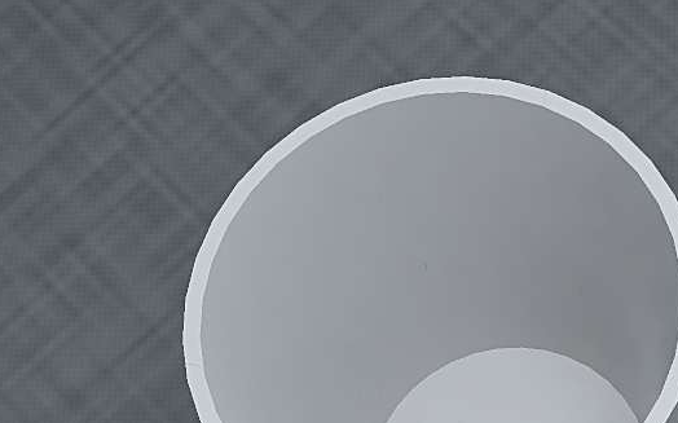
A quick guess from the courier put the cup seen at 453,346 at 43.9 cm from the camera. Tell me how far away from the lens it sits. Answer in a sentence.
The cup seen at 453,346 sits 51.5 cm from the camera.
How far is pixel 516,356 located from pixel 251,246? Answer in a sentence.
The segment joining pixel 516,356 and pixel 251,246 has a length of 8.2 cm.
